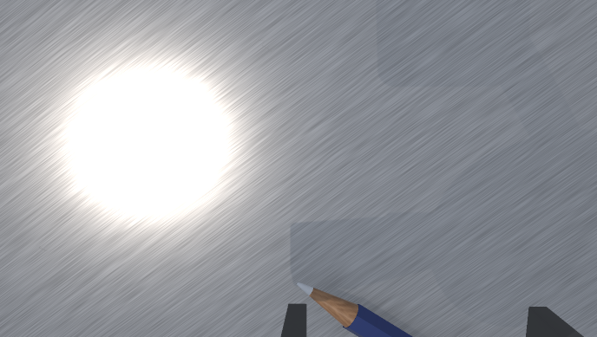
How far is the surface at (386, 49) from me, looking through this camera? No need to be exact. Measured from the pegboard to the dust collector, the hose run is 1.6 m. ~0.16 m
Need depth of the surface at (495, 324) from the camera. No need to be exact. ~0.17 m
